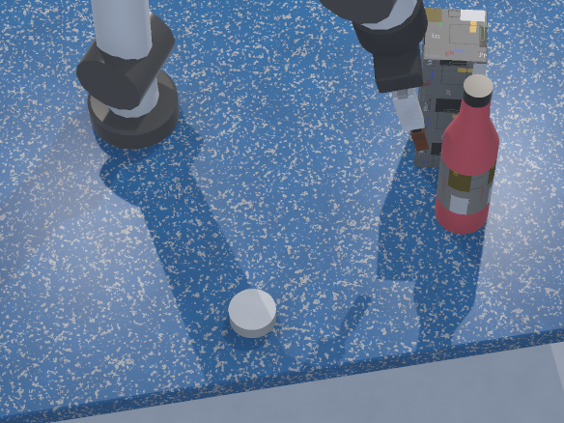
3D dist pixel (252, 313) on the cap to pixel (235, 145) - 0.24 meters
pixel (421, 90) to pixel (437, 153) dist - 0.12 meters
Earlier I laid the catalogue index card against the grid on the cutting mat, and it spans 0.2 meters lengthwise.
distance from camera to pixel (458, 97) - 1.75 meters
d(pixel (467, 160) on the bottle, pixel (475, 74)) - 0.1 meters
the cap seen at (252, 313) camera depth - 1.74 meters
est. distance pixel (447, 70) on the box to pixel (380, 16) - 0.3 meters
